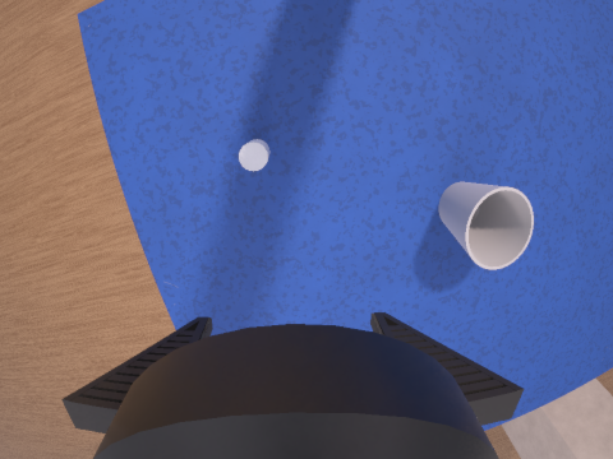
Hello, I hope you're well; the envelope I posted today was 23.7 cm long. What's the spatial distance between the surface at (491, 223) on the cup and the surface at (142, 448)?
~40.2 cm

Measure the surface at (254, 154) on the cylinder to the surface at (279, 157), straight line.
~5.1 cm

